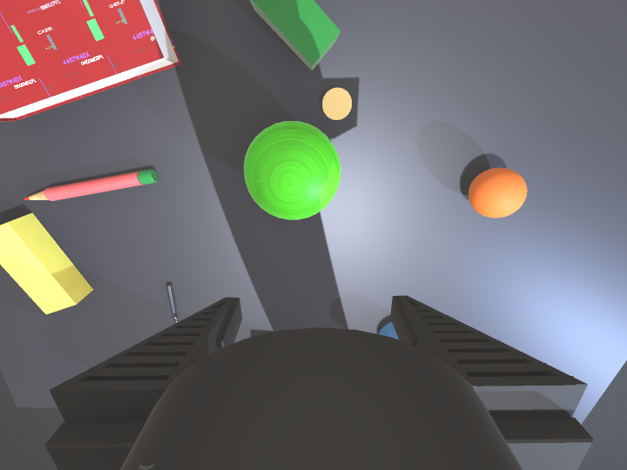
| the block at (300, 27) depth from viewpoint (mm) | 189 |
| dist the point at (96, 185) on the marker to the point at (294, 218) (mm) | 178 |
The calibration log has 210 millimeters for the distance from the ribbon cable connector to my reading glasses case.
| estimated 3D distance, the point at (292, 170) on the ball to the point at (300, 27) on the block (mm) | 94 |
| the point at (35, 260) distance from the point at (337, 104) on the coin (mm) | 300 |
